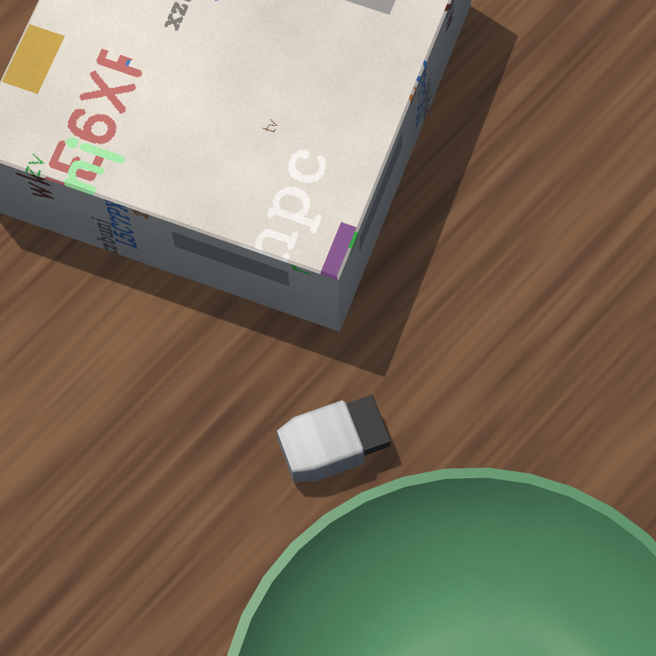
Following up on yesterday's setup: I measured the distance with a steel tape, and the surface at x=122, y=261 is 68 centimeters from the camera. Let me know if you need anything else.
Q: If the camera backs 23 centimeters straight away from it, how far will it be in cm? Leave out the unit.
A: 91
